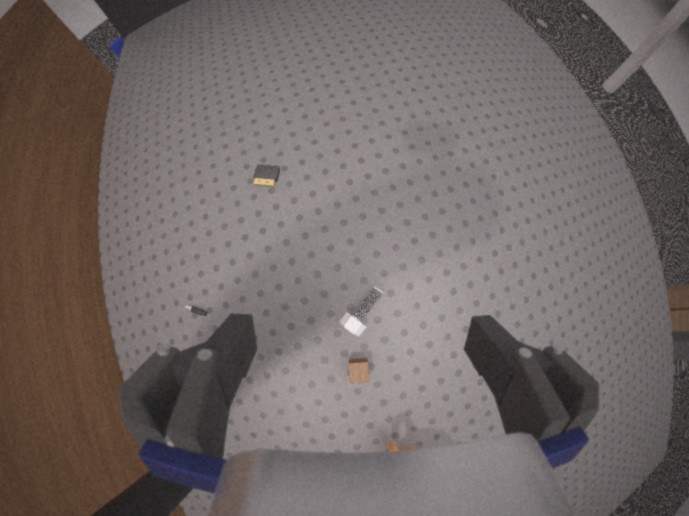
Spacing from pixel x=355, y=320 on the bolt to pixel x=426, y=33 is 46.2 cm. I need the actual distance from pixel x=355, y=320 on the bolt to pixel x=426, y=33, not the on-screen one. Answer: 46.2 cm
